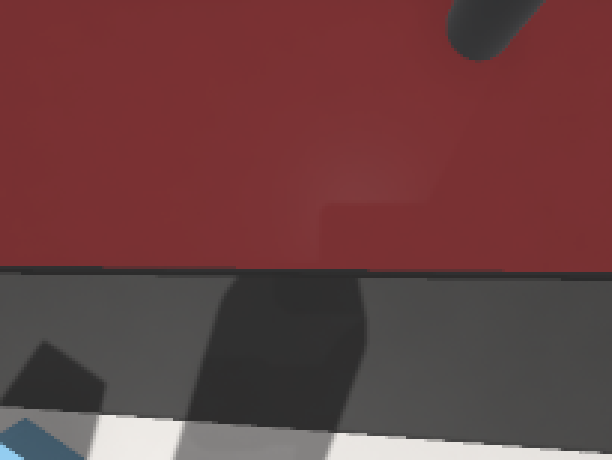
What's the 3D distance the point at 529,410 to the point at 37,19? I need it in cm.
About 97.7 cm.

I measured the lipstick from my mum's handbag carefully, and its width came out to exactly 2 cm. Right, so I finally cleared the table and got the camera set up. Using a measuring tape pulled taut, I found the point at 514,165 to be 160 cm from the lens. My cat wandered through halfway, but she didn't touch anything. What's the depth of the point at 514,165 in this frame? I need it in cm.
160 cm.

